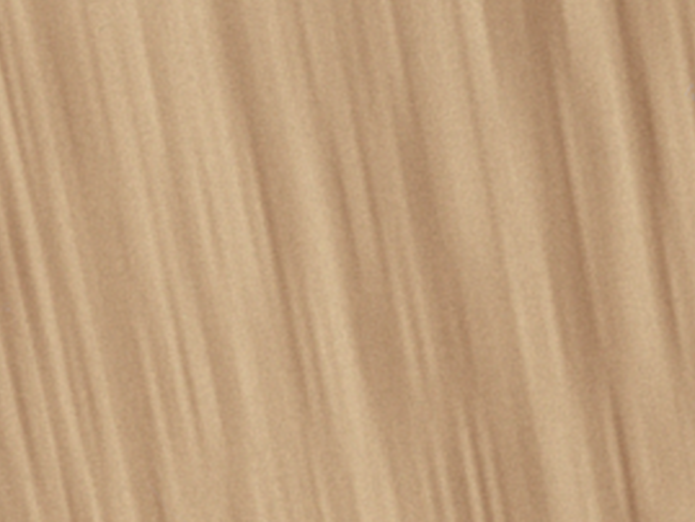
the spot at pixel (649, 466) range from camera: 26 centimetres
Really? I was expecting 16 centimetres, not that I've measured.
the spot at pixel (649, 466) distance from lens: 26 centimetres
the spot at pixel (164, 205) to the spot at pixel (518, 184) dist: 6 centimetres
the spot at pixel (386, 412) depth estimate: 25 centimetres
